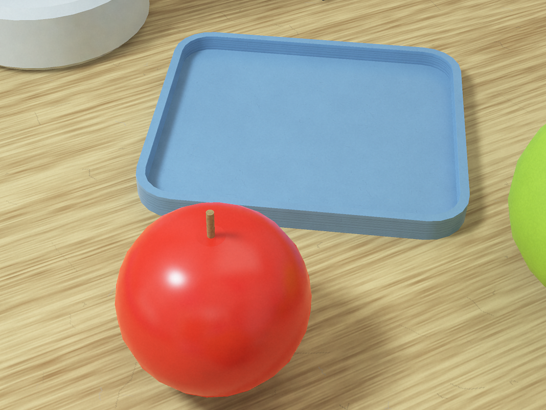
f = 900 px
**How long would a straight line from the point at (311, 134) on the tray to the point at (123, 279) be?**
Going straight from the point at (311, 134) on the tray to the point at (123, 279) covers 147 mm.

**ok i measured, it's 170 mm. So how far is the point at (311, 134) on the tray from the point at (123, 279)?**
Going straight from the point at (311, 134) on the tray to the point at (123, 279) covers 170 mm.

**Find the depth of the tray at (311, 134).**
The depth at the tray at (311, 134) is 471 mm.

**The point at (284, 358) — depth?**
The range from the camera to the point at (284, 358) is 335 mm.

